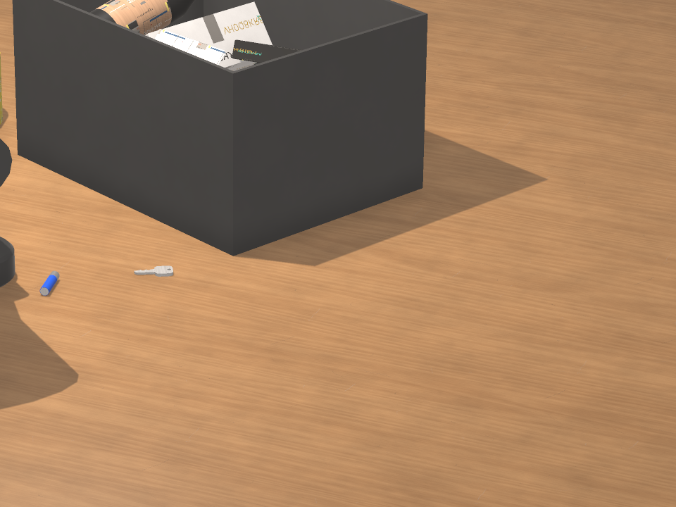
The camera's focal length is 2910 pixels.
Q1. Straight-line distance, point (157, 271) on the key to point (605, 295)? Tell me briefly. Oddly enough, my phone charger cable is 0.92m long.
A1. Estimated: 0.5m.

